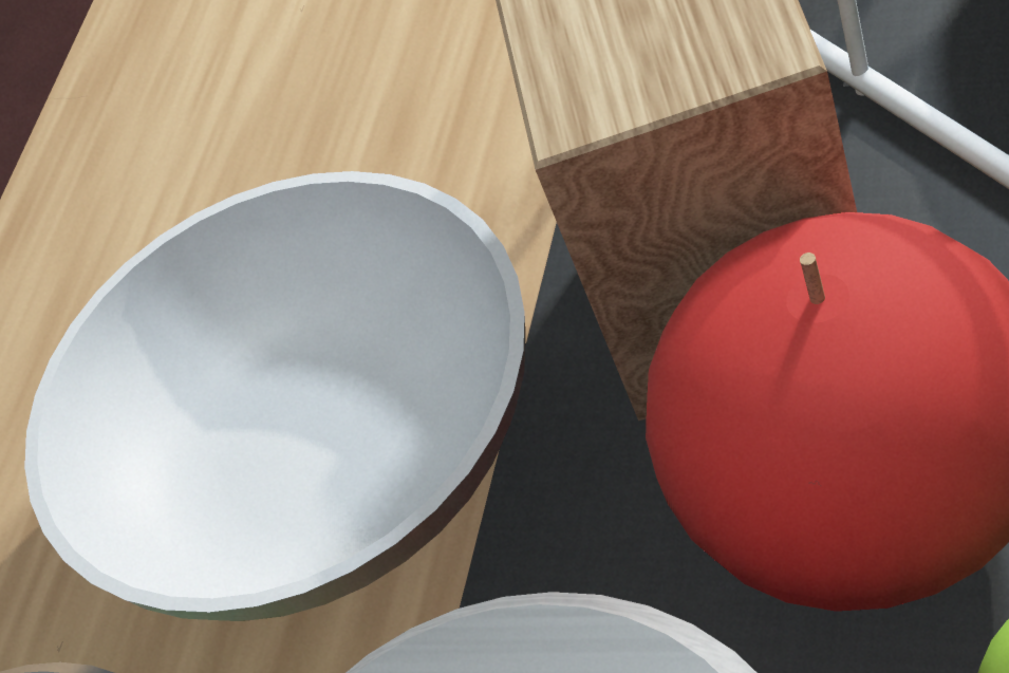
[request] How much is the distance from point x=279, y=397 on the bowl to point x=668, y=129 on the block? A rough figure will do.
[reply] Approx. 5 inches
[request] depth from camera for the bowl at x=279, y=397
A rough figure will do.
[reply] Approx. 16 inches
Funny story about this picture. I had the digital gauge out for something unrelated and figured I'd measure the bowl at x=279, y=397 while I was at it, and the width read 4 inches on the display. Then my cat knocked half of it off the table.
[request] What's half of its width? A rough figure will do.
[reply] 2 inches
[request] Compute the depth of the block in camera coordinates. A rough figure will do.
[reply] Approx. 11 inches
